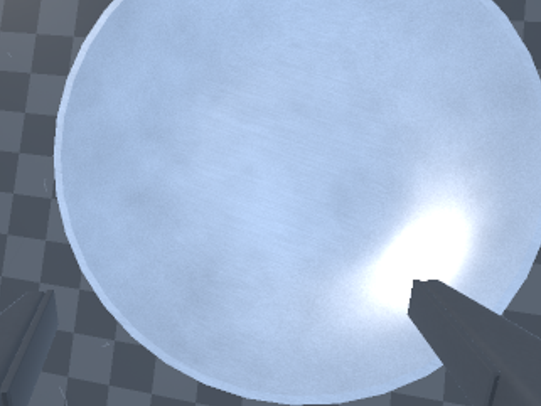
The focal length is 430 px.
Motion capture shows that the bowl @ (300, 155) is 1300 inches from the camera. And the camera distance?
About 7.8 inches, going by the photo. Is 1300 inches a typo?
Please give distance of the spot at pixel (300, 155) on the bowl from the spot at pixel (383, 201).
1.6 inches
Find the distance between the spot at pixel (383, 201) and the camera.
7.9 inches
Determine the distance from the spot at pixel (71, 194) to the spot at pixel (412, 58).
5.9 inches
